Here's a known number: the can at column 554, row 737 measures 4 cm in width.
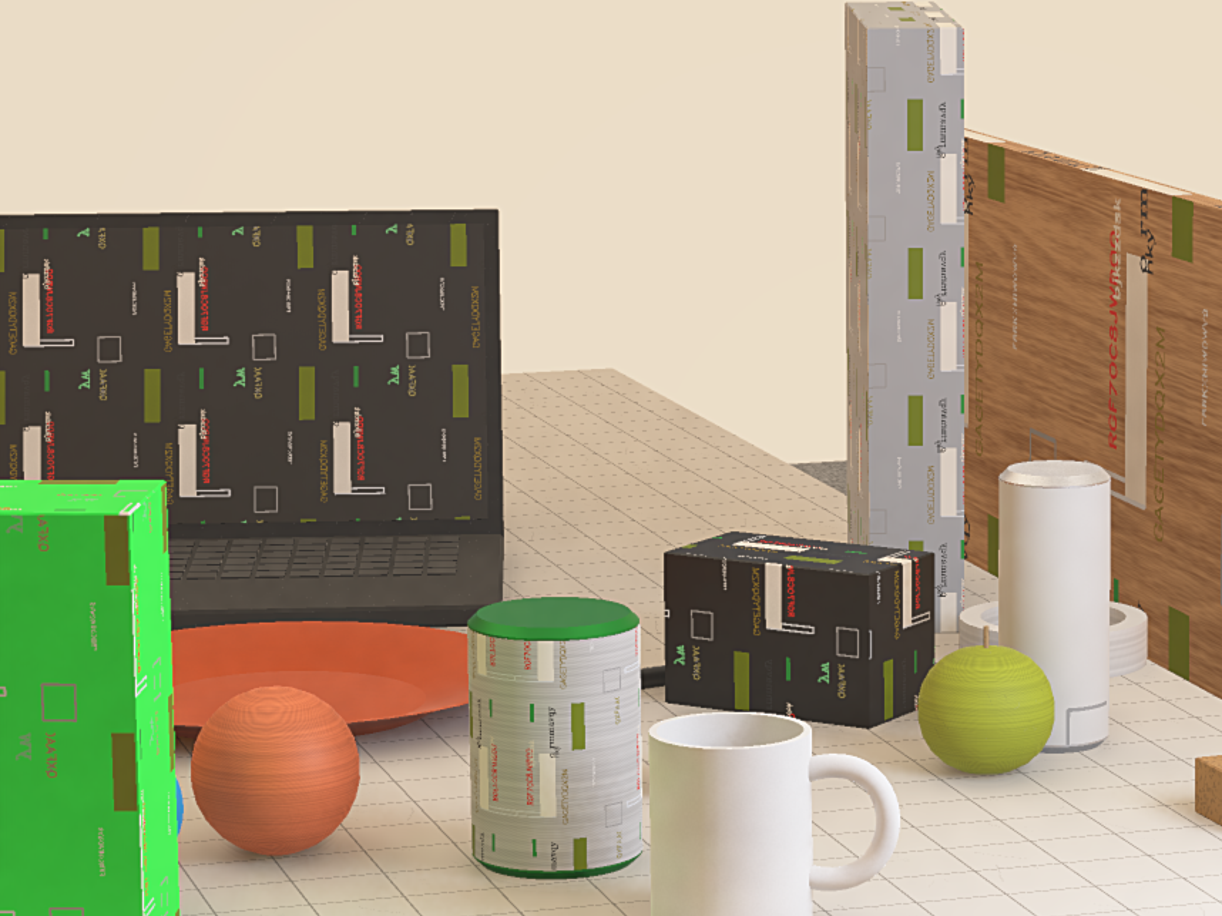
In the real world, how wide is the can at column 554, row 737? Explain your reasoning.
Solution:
Real size = 4.0 cm, as given
So the width is 4.0 cm.
